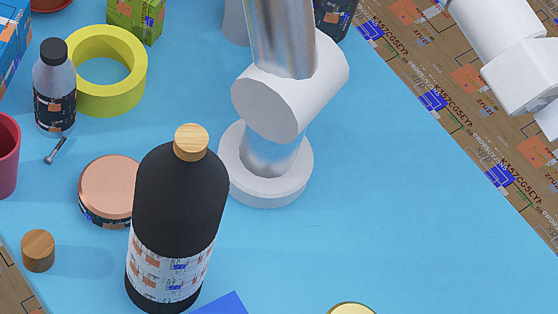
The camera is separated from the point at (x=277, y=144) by 1098 millimeters.
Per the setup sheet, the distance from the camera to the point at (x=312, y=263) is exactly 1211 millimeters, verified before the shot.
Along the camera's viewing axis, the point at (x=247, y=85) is 1064 millimeters out.
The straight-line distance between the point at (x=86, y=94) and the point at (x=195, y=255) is 314 millimeters.
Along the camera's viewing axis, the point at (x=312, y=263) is 1211 millimeters out.
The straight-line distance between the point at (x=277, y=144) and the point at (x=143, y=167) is 241 millimeters.
